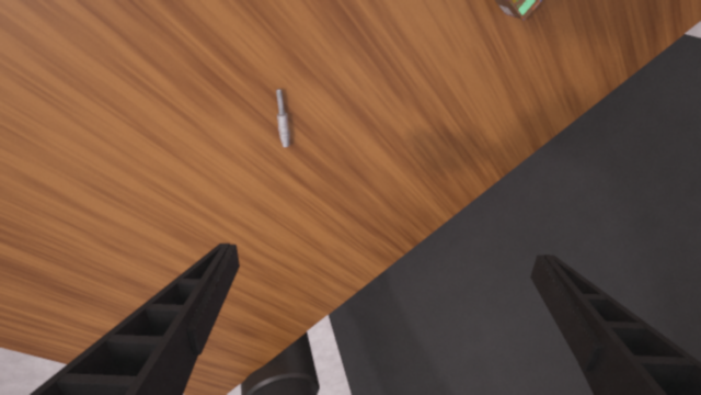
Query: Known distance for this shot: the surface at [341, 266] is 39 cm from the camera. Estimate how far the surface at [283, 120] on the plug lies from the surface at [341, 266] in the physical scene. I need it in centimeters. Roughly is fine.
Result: It comes to 17 cm.
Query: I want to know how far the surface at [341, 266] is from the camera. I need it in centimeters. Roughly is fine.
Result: From what you told me, 39 cm.
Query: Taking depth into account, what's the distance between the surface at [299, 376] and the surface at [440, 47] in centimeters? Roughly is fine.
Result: It comes to 38 cm.
